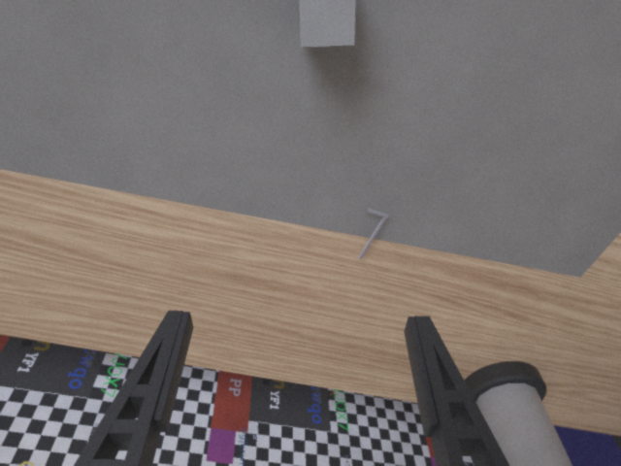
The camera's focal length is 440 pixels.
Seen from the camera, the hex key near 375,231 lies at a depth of 35 cm.
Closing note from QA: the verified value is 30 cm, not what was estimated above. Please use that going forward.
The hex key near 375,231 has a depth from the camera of 30 cm.
